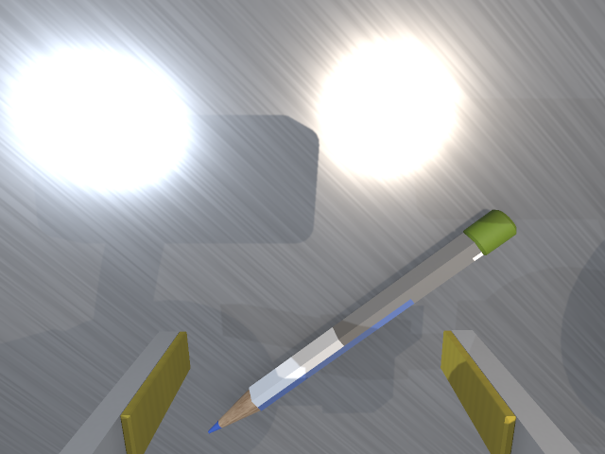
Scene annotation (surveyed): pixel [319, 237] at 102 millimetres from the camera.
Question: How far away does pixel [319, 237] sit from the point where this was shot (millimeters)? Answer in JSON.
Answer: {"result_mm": 102}

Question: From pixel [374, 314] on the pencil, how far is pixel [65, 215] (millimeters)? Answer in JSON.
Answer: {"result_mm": 95}

